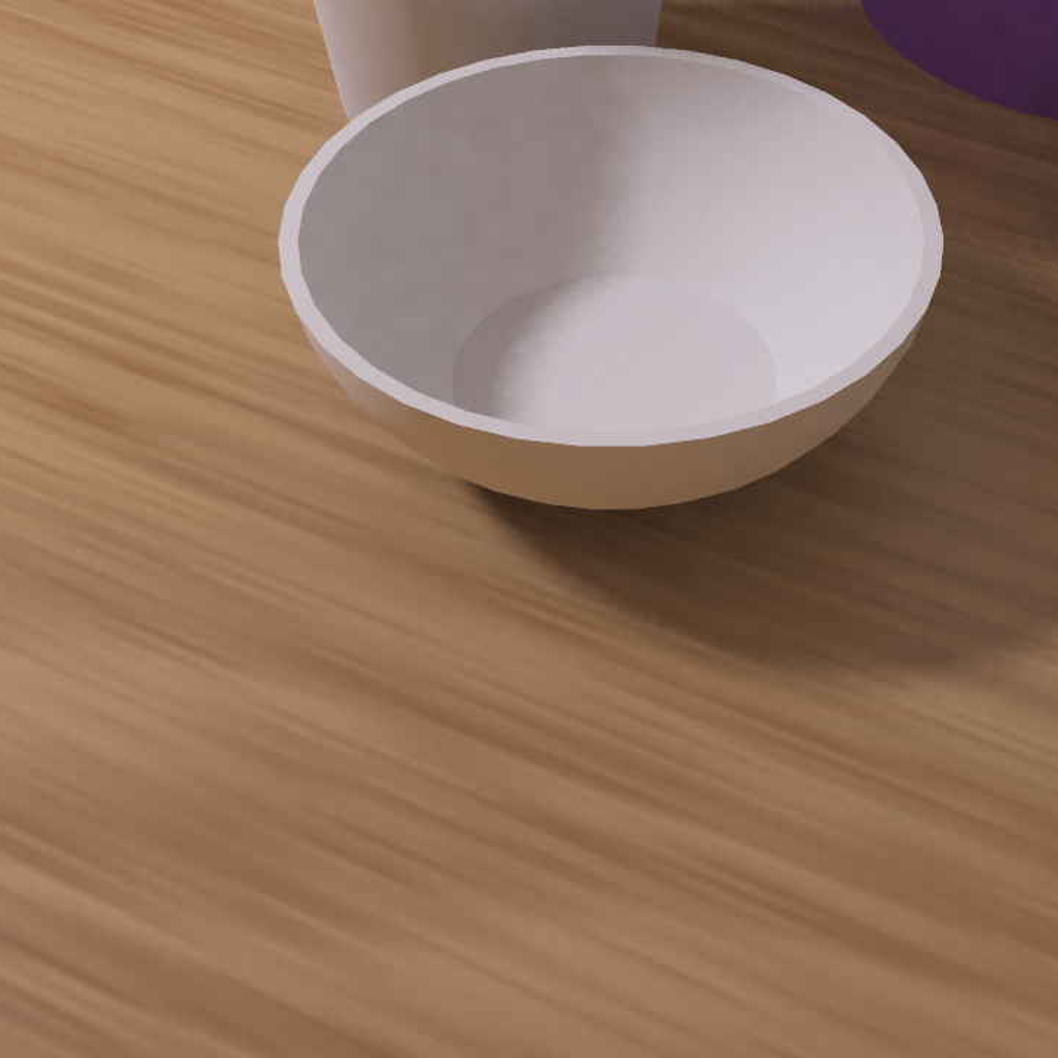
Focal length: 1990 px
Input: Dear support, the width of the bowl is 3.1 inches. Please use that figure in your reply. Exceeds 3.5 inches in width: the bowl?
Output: no
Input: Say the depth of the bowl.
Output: 11 inches
